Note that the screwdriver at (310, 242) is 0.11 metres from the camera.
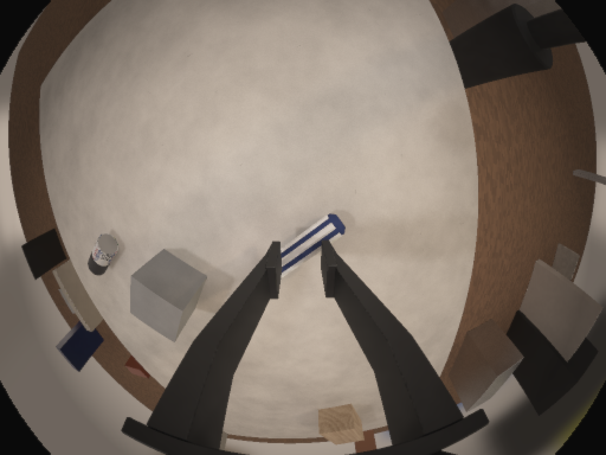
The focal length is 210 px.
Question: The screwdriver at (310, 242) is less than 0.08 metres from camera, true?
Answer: No

